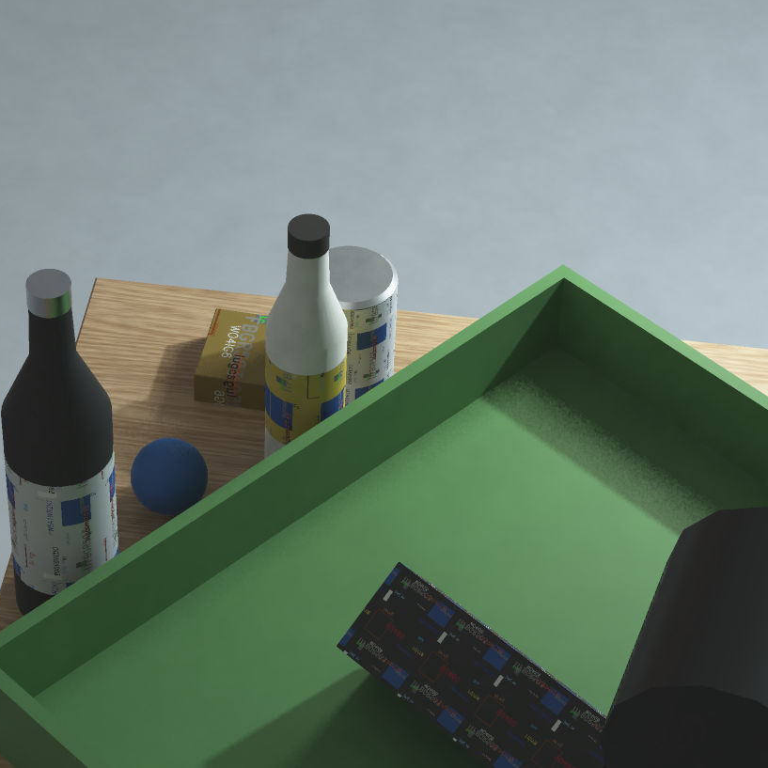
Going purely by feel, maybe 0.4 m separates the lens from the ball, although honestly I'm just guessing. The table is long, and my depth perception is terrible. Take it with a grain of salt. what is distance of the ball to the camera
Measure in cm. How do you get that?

True size: about 5.6 cm
Edge pixels: (131, 476), (207, 476)
Size in the image = 207 - 131 = 76 px
Focal length: about 2730 px
Depth = focal length * true size / size in the image = 2730 * 5.6 / 76 = 201.2 cm
